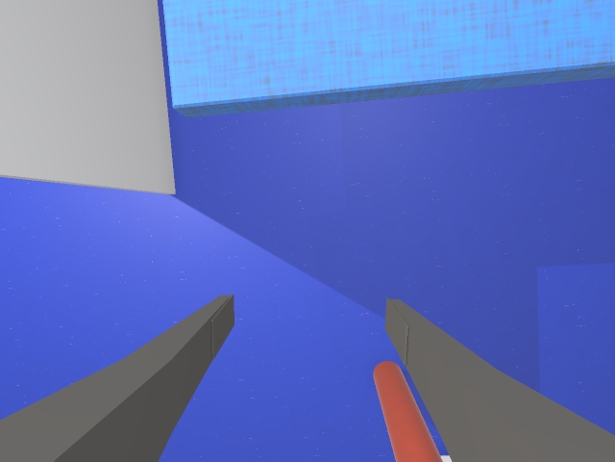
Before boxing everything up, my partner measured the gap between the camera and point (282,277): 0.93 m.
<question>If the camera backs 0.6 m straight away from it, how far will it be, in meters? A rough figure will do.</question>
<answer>1.53</answer>
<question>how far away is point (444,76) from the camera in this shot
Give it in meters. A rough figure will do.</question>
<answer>0.23</answer>
